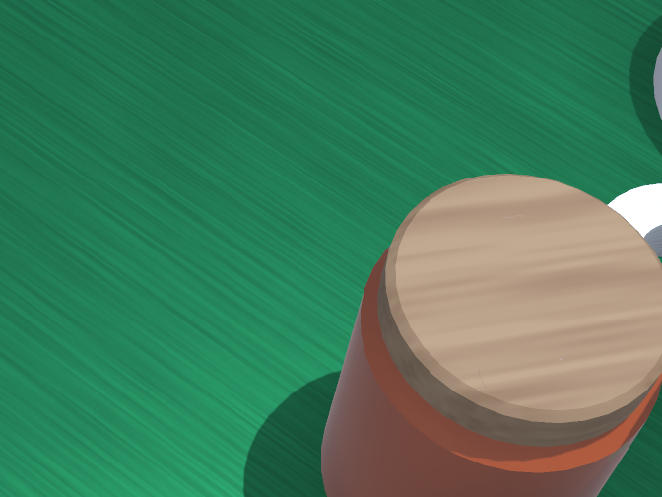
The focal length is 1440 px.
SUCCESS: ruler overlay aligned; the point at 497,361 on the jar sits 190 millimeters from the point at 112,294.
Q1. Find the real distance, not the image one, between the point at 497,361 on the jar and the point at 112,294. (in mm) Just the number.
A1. 190

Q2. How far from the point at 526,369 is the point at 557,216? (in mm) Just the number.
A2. 56

